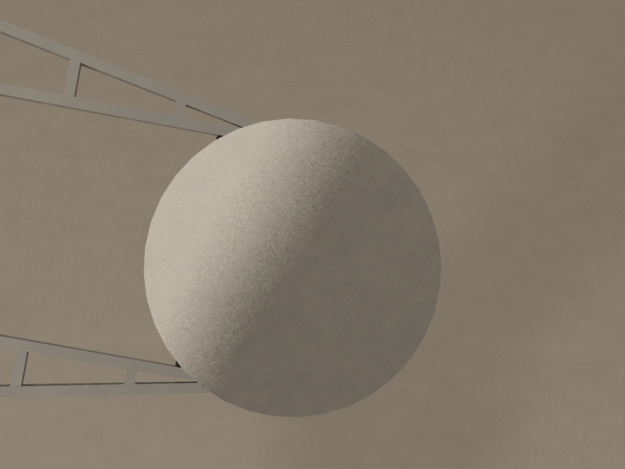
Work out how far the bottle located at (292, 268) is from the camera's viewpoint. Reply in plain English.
Seen from the camera, the bottle located at (292, 268) lies at a depth of 0.318m.
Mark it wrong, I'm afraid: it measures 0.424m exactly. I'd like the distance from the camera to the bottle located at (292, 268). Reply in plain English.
Measured from the camera, the bottle located at (292, 268) is 0.424m away.
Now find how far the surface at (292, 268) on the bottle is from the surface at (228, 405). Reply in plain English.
In the real scene, the surface at (292, 268) on the bottle and the surface at (228, 405) are separated by 2.548m, point to point.
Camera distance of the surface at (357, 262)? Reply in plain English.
The camera is separated from the surface at (357, 262) by 0.426m.
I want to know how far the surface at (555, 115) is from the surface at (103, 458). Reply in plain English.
The vector from the surface at (555, 115) to the surface at (103, 458) has a length of 1.675m.
